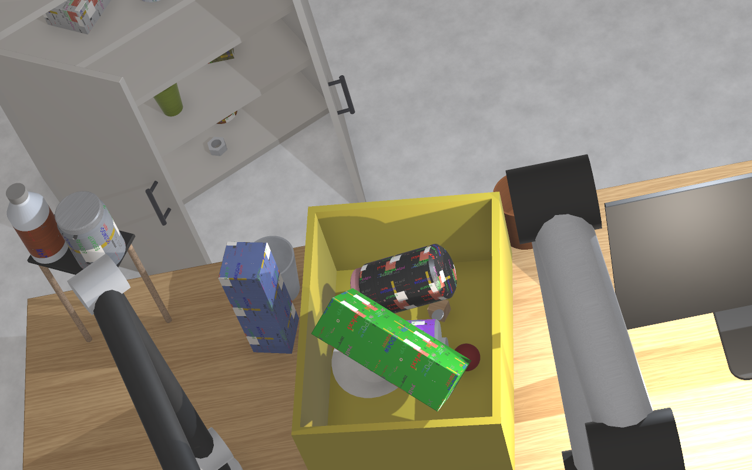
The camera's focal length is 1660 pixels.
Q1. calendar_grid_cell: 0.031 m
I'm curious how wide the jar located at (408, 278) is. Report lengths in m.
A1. 0.08 m.

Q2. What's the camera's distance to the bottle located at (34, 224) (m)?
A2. 2.44 m.

